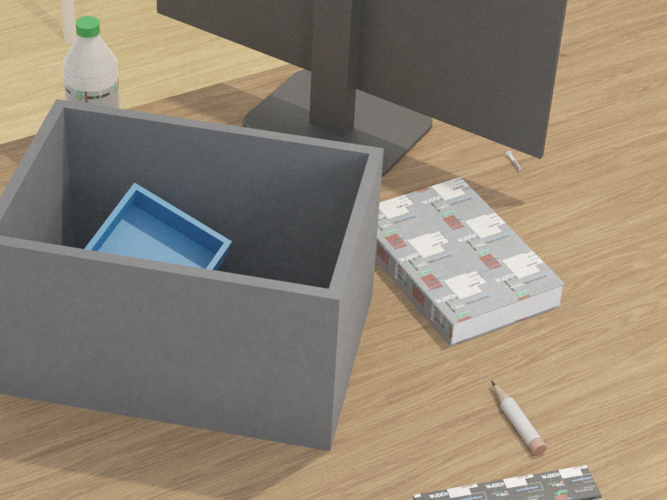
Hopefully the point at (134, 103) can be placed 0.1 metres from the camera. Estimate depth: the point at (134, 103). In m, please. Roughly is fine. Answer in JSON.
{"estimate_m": 3.6}
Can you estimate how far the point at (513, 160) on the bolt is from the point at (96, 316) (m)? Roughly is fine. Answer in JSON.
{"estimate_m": 0.7}
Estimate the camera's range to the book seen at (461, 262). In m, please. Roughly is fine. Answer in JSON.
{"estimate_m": 2}
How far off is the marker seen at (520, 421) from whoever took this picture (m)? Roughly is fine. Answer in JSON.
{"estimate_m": 1.8}
